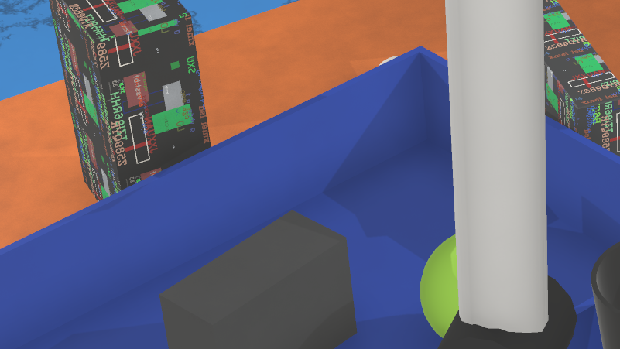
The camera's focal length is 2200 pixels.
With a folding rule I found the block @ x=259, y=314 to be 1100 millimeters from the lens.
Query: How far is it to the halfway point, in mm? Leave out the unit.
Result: 550
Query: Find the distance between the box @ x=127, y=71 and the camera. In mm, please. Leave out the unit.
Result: 1186
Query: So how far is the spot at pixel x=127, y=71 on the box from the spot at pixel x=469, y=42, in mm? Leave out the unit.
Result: 376
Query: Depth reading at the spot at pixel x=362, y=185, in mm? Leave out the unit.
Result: 1277
